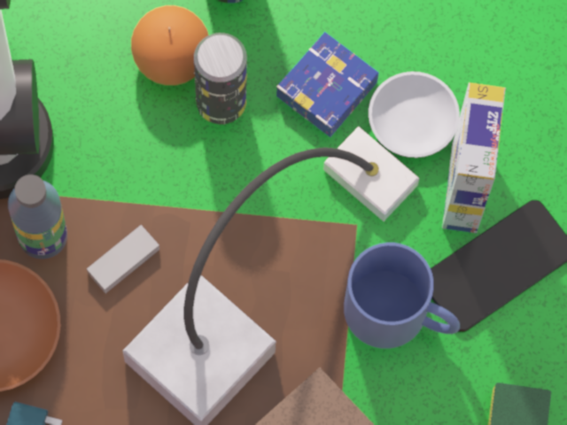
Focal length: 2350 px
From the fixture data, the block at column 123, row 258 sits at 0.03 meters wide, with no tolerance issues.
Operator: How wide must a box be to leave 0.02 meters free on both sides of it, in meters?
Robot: 0.07 meters
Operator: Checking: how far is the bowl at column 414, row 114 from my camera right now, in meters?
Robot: 2.36 meters
